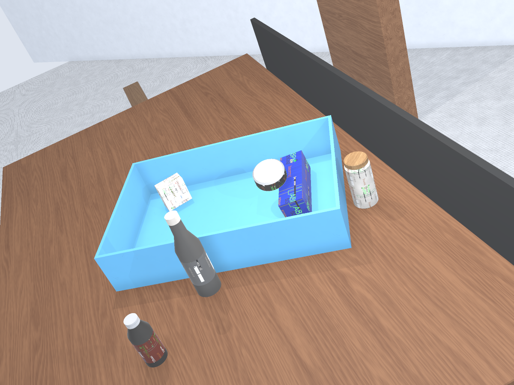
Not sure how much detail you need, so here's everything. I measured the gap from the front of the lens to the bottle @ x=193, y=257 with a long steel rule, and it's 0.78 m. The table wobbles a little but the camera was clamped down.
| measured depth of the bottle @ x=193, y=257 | 0.78 m |
